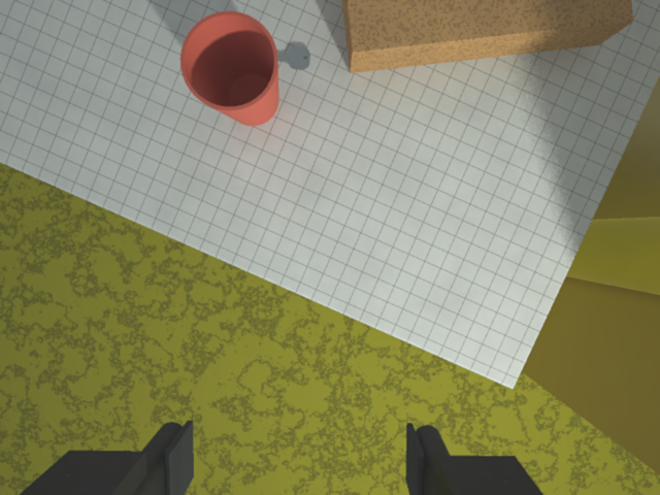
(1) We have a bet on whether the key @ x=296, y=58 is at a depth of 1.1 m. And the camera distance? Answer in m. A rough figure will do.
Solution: 0.45 m.
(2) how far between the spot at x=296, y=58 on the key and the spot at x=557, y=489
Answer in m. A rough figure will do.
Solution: 1.49 m.
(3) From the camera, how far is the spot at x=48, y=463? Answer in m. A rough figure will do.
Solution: 1.35 m.
